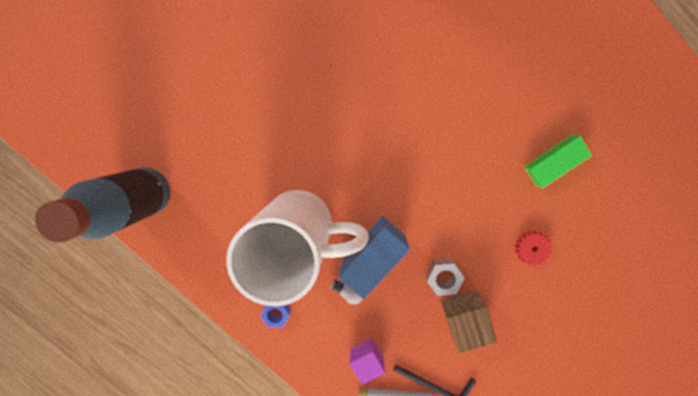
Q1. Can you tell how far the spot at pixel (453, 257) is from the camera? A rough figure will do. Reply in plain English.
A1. Maybe 42 centimeters.

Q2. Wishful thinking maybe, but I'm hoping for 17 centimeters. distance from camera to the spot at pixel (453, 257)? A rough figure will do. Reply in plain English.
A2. Roughly 42 centimeters.

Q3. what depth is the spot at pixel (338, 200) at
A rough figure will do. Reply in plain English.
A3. About 42 centimeters.

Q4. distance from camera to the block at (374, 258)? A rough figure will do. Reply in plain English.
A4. 38 centimeters.

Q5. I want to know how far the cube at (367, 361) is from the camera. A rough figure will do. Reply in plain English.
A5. Somewhere near 42 centimeters.

